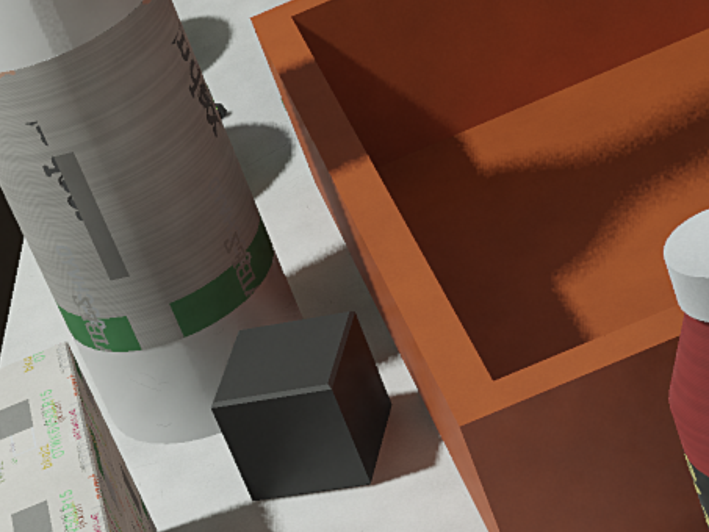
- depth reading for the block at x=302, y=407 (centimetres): 75
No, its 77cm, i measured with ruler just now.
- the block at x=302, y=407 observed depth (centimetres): 77
